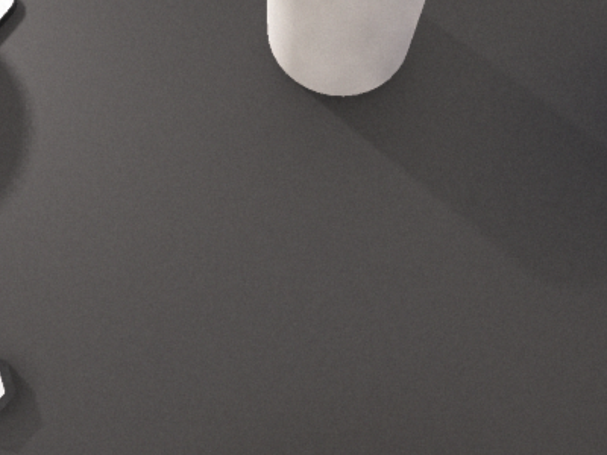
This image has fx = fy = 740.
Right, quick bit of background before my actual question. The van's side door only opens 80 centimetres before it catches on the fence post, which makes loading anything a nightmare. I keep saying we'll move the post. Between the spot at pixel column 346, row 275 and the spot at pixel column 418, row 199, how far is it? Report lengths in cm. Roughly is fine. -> 4 centimetres.
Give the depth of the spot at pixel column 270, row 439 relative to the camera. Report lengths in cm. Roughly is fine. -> 23 centimetres.
